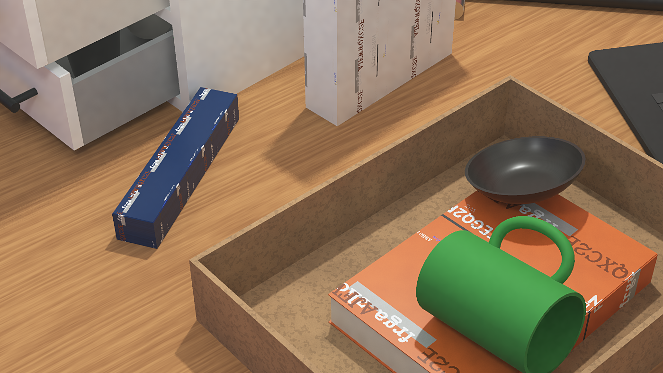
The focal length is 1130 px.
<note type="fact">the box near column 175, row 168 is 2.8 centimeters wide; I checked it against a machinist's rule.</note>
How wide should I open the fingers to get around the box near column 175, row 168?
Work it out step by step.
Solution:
Physical size: about 2.8 cm (from the question)
There's nothing to calculate: the width is 2.8 cm.
